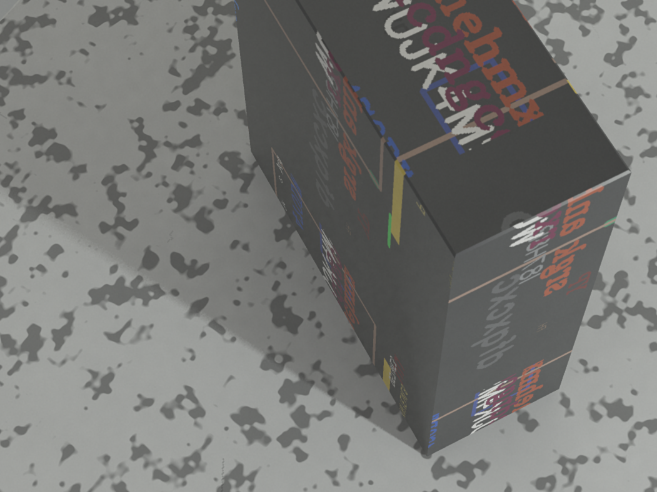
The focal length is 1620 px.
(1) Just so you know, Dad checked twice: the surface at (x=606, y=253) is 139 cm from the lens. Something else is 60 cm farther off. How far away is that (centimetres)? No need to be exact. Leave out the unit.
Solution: 199
